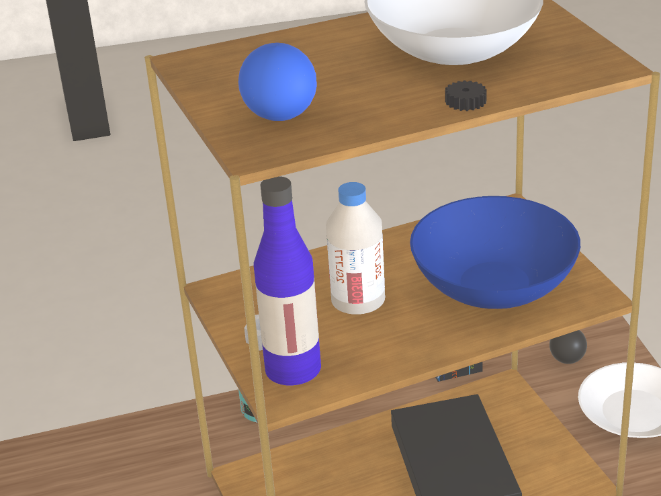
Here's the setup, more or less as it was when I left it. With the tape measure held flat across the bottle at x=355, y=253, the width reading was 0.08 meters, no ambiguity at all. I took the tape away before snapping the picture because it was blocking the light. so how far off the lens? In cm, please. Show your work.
True size = 8.0 cm, as given
Endpoints: (327, 249), (382, 246)
Apparent size = √((382 − 327)² + (249 − 246)²) = 55 px
Focal length ≈ 1310 px
Depth = focal length × true size / apparent size = 1310 × 8.0 / 55 = 190.5 cm
